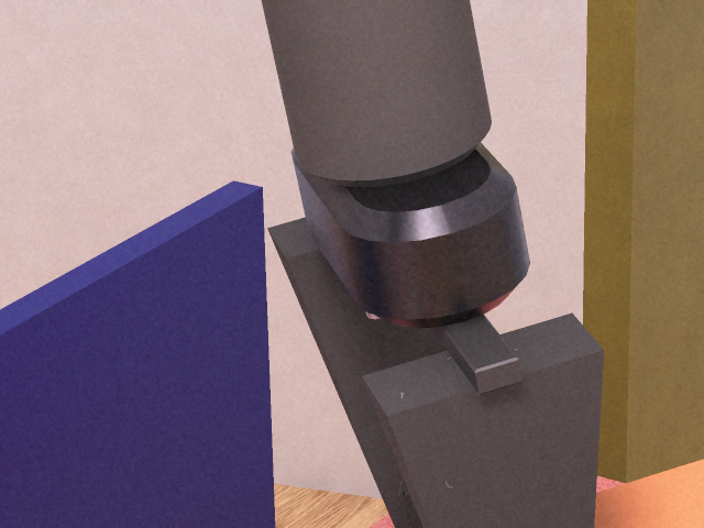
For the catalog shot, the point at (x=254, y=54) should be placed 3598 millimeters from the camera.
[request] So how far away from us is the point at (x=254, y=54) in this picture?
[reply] 2943 millimeters
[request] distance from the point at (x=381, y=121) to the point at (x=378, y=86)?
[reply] 8 millimeters
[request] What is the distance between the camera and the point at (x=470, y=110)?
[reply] 556 millimeters
